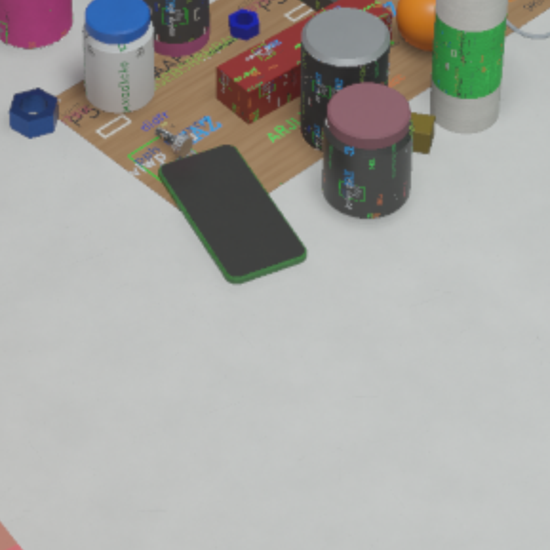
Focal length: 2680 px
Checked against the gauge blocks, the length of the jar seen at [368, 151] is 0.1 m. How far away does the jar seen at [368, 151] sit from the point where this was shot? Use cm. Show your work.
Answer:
Real size ≈ 10.0 cm (from the question)
Opposite edges: (367, 84), (367, 217)
Apparent size = 217 - 84 = 133 px
Depth = focal length · real size / apparent size = 2680 · 10.0 / 133 = 201.5 cm
